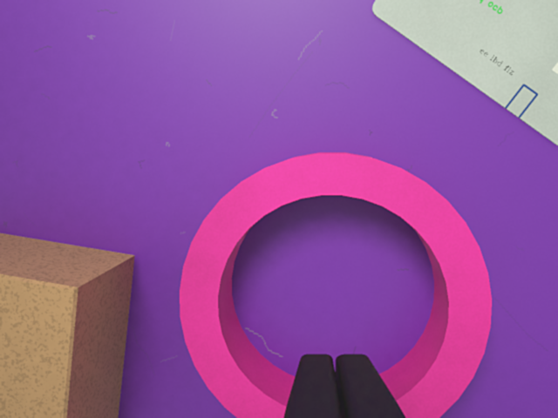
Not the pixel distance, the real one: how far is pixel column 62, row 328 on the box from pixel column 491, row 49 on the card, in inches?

about 6.6 inches

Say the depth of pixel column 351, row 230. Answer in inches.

about 7.5 inches

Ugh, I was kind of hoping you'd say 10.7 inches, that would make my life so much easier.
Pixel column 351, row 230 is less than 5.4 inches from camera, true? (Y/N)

N

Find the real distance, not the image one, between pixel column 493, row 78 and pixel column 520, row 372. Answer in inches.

about 4.2 inches

